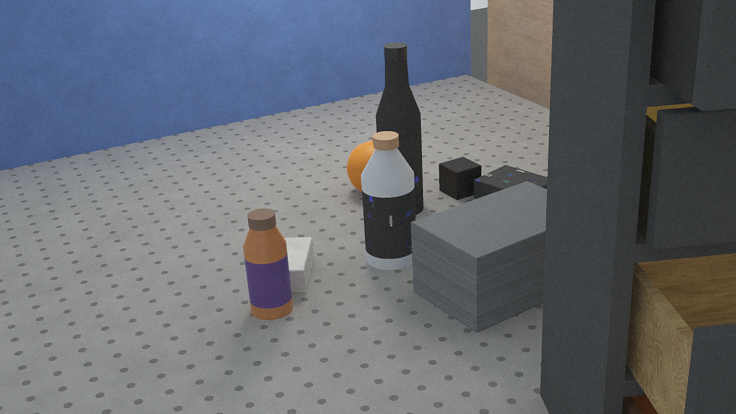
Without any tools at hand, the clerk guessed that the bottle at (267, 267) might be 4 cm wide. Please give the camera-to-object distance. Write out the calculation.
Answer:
True size ~ 4.7 cm
Edge pixels: (245, 266), (288, 261)
Apparent size = sqrt((288 - 245)**2 + (266 - 261)**2) = 43 px
Focal length ~ 880 px
Distance from the camera = focal length * true size / apparent size = 880 * 4.7 / 43 = 96.2 cm
